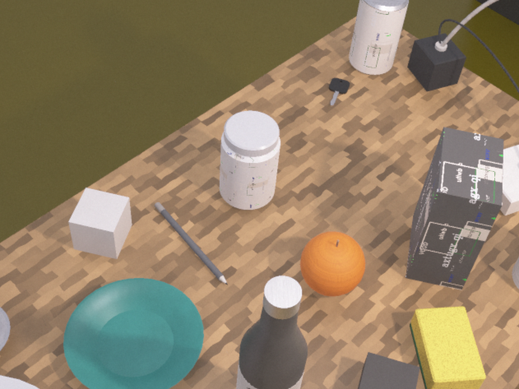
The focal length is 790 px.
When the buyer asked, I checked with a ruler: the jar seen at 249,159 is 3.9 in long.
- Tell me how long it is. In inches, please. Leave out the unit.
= 3.9
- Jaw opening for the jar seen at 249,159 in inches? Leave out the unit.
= 2.1
